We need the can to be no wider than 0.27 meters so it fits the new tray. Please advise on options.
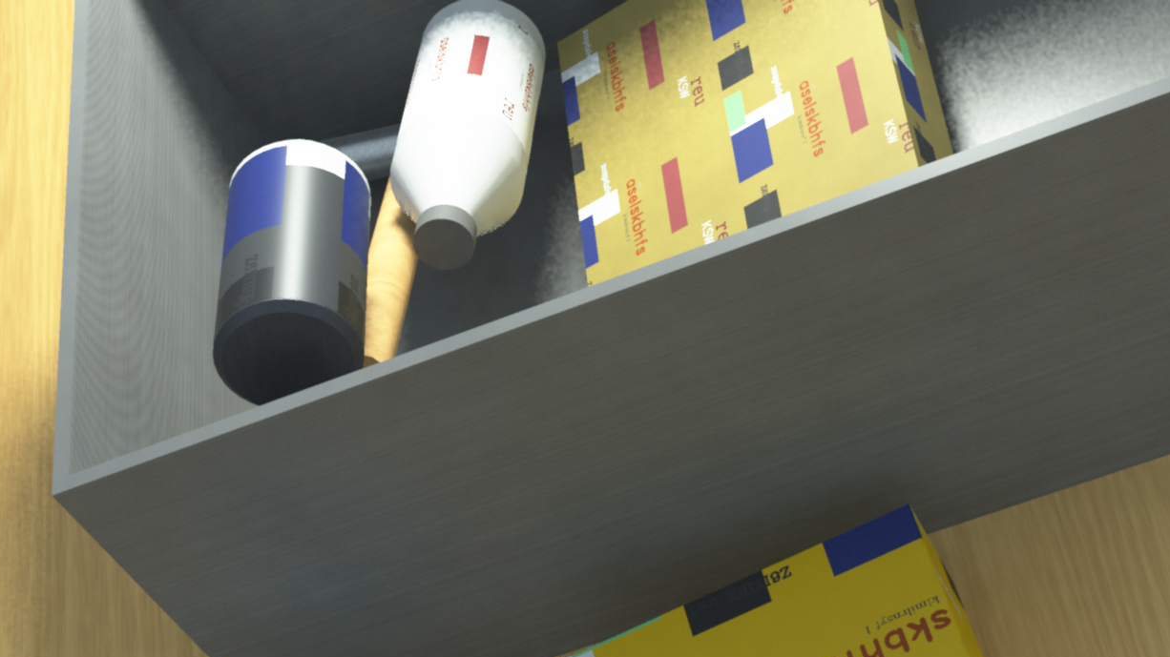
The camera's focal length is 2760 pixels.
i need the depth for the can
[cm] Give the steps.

True span: about 6.4 cm
Endpoints: (221, 270), (366, 276)
Apparent span = sqrt((366 - 221)^2 + (276 - 270)^2) = 145 px
Distance from the camera = focal length * true span / apparent span = 2760 * 6.4 / 145 = 121.8 cm
